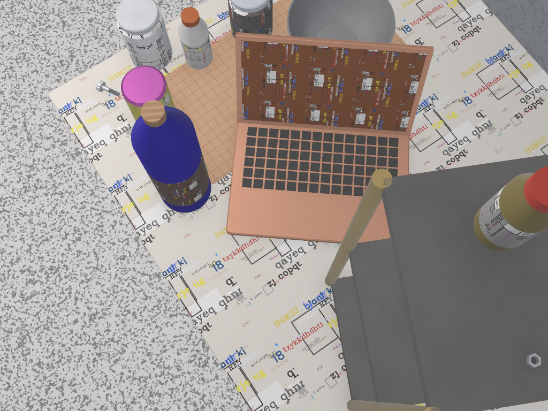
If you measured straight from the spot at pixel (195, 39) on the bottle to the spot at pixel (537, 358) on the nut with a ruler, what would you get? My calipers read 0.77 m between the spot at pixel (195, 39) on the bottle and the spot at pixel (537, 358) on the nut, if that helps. 0.77 m
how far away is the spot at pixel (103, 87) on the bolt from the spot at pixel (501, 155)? ~0.716 m
